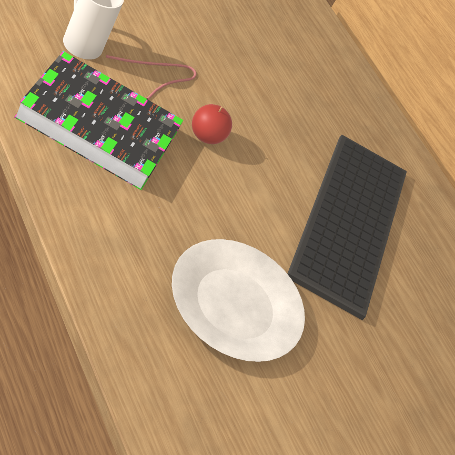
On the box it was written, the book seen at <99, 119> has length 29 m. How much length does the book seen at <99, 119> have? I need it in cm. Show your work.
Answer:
29 m can't be right, so I'll go by the picture.
Distance ≈ 149.2 cm
Endpoints: (36, 82), (162, 155)
Apparent size = sqrt((162 - 36)^2 + (155 - 82)^2) = 146 px
Focal length ≈ 1000 px
Actual size = distance * apparent size / focal length = 149.2 * 146 / 1000 = 21.8 cm
